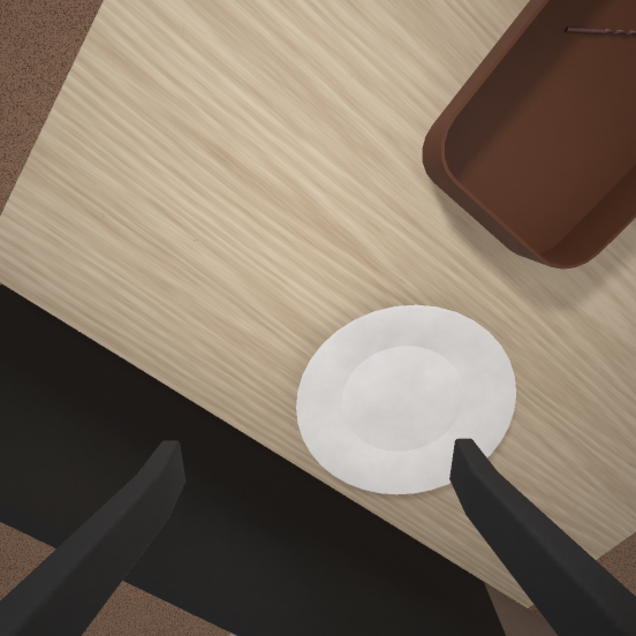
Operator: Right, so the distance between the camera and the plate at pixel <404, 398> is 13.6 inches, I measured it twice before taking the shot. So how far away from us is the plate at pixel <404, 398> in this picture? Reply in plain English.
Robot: Depth: 13.6 inches.
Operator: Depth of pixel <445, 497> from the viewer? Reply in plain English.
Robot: The camera is 15.3 inches from pixel <445, 497>.
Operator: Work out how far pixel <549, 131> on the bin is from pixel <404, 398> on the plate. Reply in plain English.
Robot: 9.3 inches
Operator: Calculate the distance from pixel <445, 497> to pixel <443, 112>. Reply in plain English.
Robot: Straight line: 14 inches.
